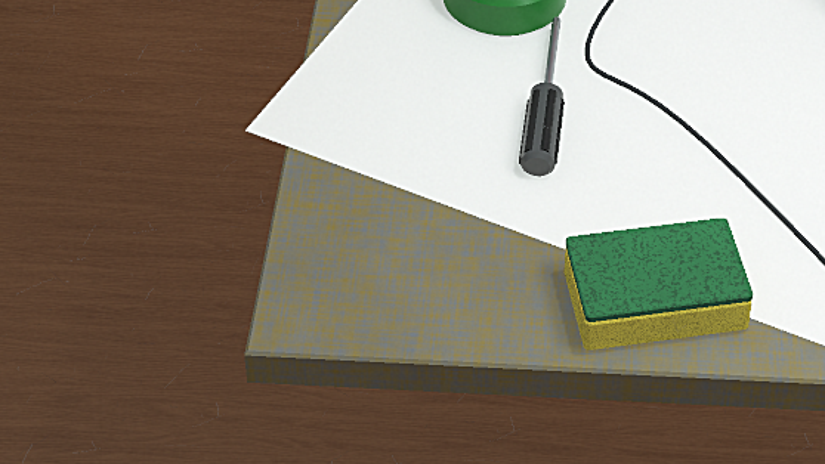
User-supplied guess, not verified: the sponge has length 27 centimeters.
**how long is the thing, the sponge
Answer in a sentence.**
My estimate is 11 centimeters.

